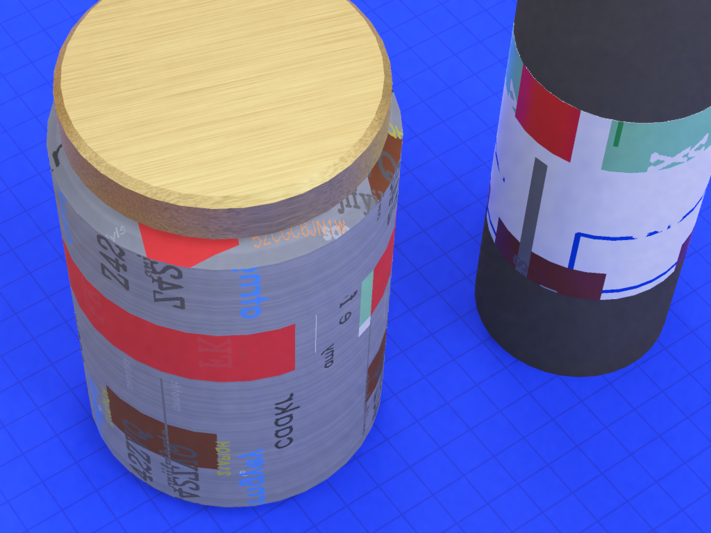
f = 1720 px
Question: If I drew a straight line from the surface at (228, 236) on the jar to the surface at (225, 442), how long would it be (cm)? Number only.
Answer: 8.4

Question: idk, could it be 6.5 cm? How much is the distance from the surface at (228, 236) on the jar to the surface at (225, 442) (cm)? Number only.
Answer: 8.4

